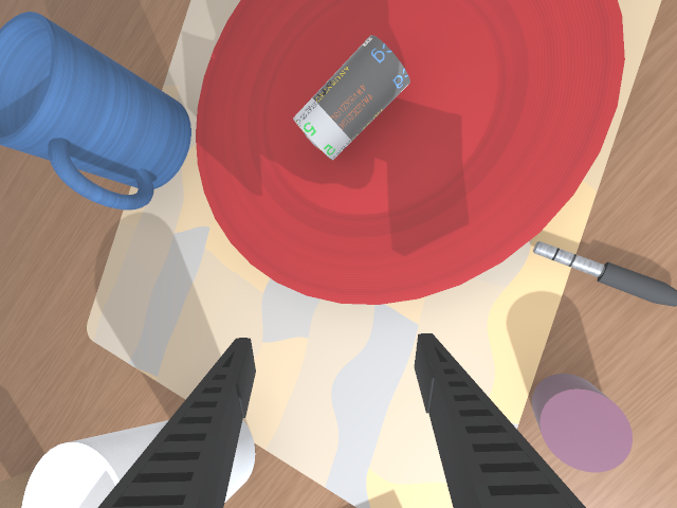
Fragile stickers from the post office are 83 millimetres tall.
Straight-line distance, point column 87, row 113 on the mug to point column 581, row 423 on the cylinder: 290 millimetres.
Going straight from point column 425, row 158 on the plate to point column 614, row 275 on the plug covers 106 millimetres.
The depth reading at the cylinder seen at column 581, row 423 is 145 millimetres.
